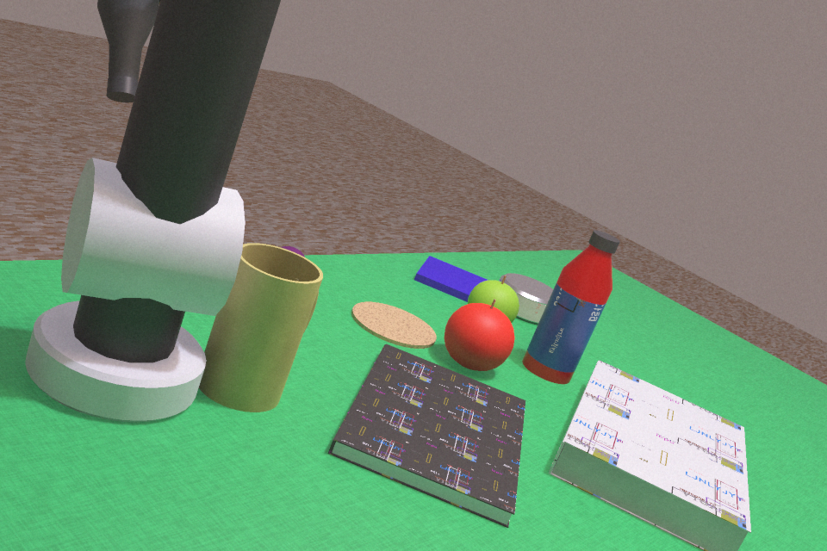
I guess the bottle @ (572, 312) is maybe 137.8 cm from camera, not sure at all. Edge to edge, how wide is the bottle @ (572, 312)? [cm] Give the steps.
Distance from the camera ~ 99.1 cm
Edge pixels: (551, 295), (599, 317)
Size in pixels = sqrt((599 - 551)**2 + (317 - 295)**2) = 53 px
Focal length ~ 930 px
Real size = distance from the camera * size in pixels / focal length = 99.1 * 53 / 930 = 5.6 cm
